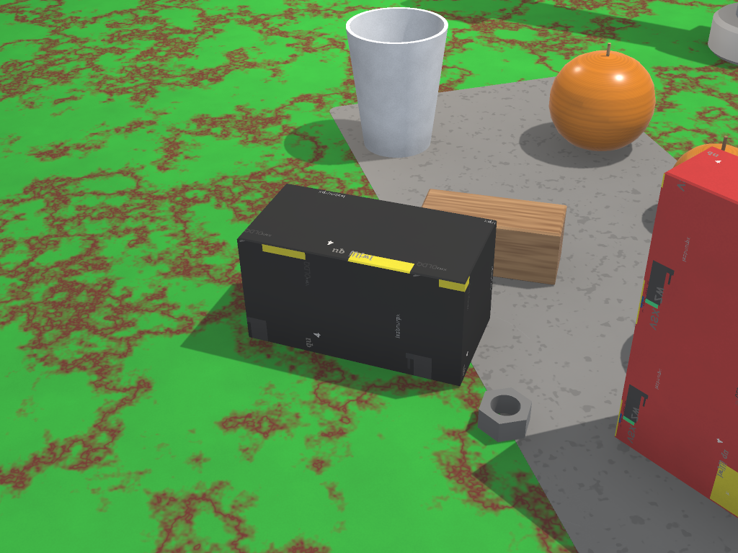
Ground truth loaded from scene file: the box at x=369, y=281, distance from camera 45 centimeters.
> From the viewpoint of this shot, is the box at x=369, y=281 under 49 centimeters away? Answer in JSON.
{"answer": true}
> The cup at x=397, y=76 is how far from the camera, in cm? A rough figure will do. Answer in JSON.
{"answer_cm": 62}
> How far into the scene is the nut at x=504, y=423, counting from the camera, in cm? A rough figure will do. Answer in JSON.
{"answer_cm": 43}
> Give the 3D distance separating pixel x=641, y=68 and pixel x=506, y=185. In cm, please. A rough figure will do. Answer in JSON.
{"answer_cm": 12}
